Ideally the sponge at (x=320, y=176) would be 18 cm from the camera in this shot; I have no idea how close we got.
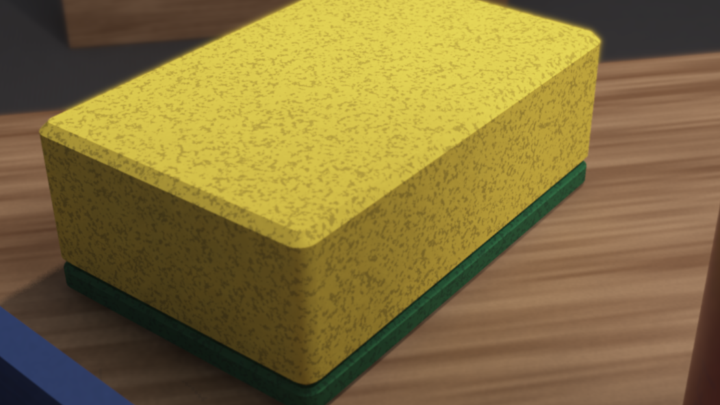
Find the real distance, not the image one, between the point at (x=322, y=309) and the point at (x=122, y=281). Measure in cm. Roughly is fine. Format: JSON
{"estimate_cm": 5}
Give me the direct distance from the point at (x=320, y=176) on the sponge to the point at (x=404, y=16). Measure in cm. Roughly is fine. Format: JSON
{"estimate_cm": 7}
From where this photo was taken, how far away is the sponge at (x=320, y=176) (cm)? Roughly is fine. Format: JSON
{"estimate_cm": 20}
